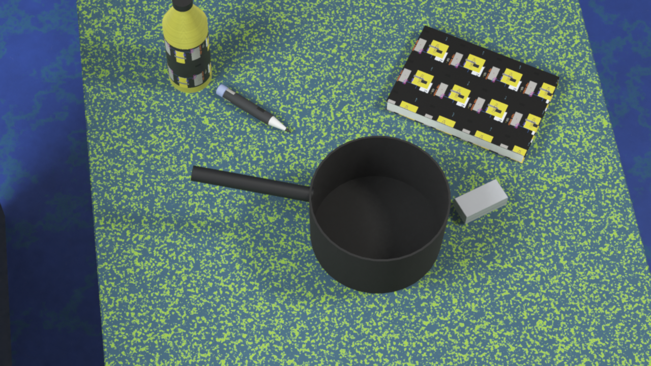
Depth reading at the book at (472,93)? about 7.8 ft
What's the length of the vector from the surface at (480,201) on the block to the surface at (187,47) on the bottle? about 1.6 ft
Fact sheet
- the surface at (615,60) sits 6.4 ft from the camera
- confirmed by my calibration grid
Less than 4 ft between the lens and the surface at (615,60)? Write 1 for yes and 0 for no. 0
